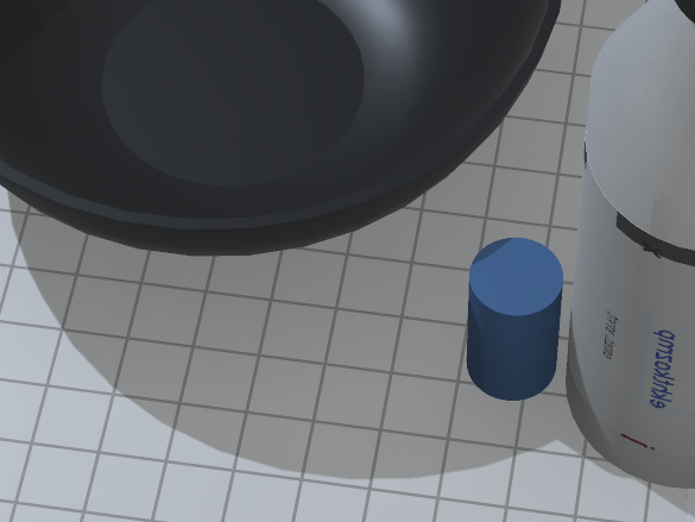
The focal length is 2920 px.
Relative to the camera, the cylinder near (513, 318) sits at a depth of 67.9 centimeters.
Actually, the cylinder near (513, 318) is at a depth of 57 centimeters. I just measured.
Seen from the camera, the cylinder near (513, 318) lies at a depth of 57 centimeters.
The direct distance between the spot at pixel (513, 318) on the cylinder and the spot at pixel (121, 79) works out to 11.9 centimeters.
